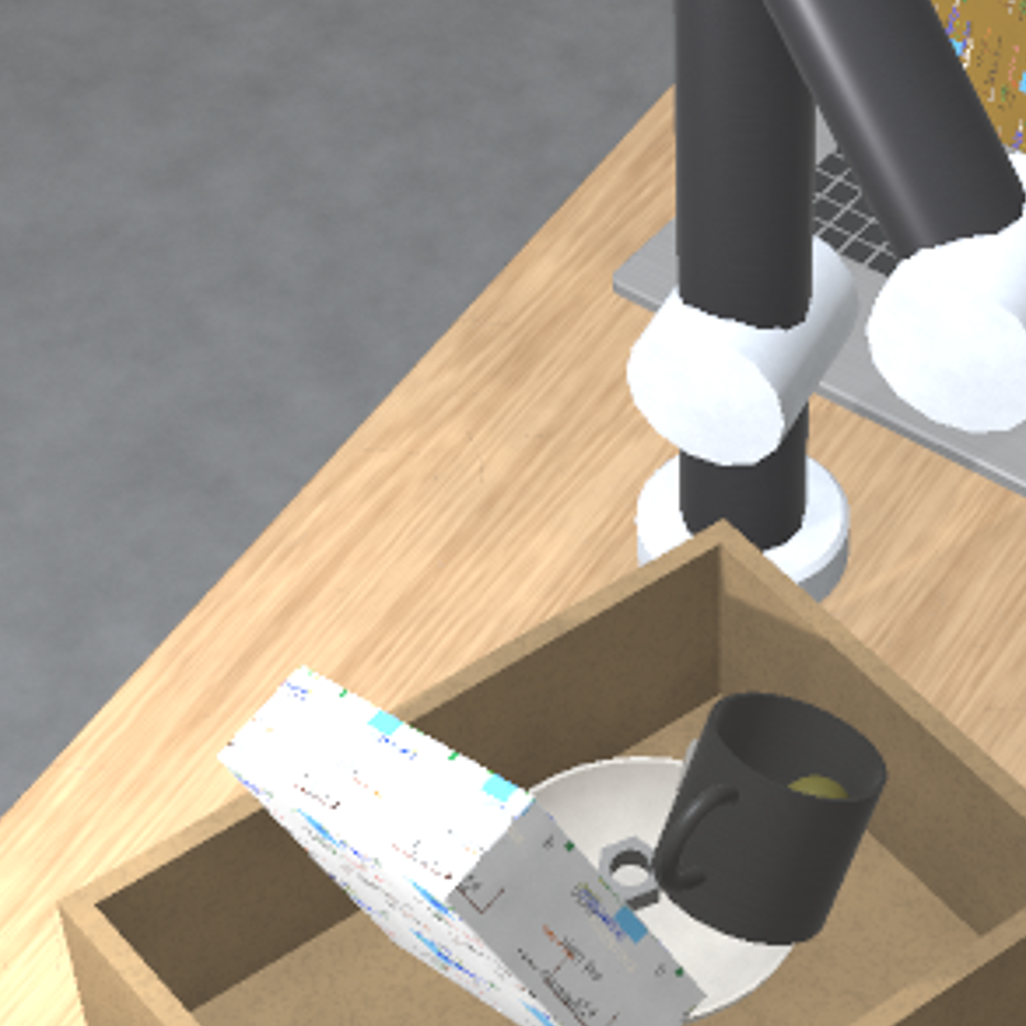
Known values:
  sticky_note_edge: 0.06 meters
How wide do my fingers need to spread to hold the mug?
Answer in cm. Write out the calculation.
Depth ≈ 165.4 cm
Opposite edges: (683, 783), (854, 856)
Apparent size = √((854 - 683)² + (856 - 783)²) = 186 px
Focal length ≈ 3460 px
Real size = depth · apparent size / focal length = 165.4 · 186 / 3460 = 8.9 cm
